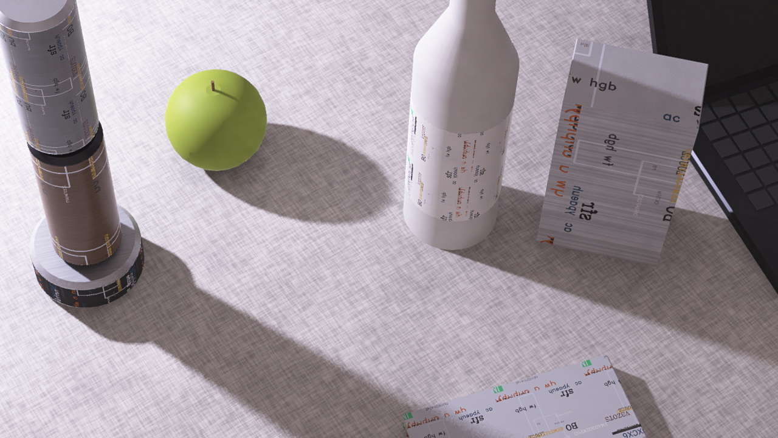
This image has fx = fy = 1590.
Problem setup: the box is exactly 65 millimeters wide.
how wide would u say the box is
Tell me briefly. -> 65 millimeters
